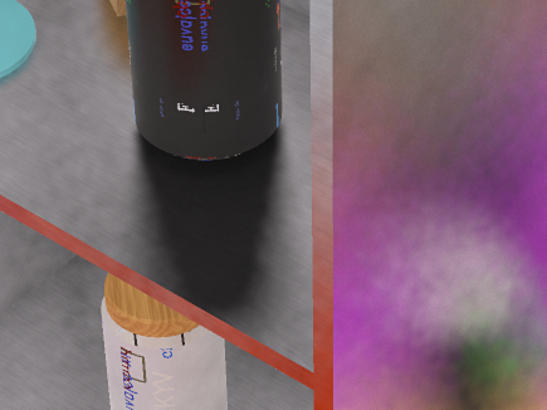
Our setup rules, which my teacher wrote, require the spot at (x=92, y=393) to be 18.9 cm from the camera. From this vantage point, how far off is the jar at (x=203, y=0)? 112 cm.
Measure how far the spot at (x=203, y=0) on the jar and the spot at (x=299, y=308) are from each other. 16.1 cm.
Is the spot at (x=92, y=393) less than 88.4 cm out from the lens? No.
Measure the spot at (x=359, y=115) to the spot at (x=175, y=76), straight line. 19.9 cm.
